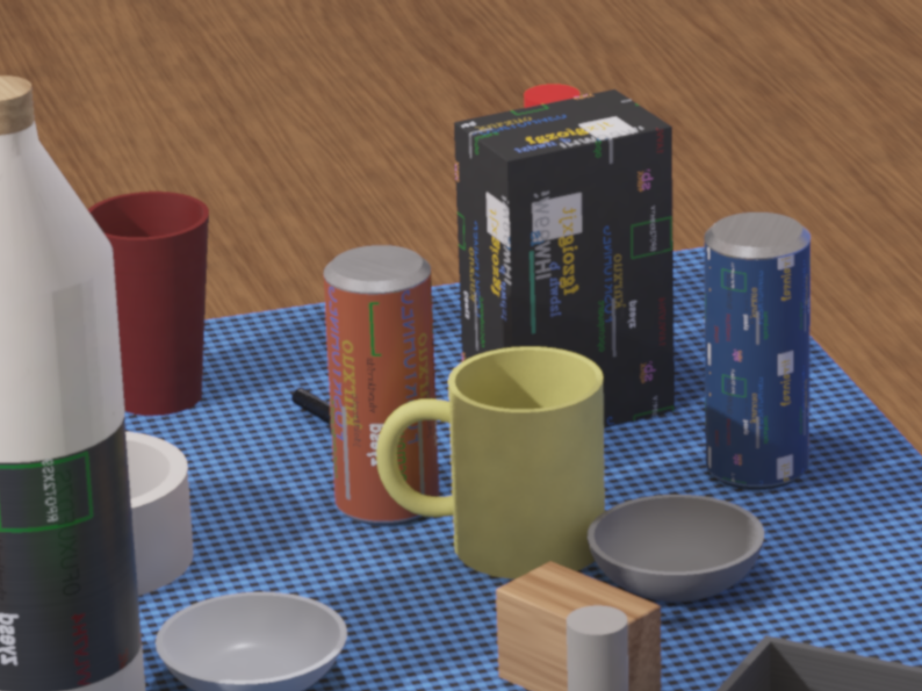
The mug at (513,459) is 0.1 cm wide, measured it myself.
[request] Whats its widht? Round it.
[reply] I think there's been a mix-up: it looks like 0.1 m, not 0.1 cm.
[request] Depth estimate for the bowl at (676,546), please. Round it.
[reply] Estimated at 2 m.
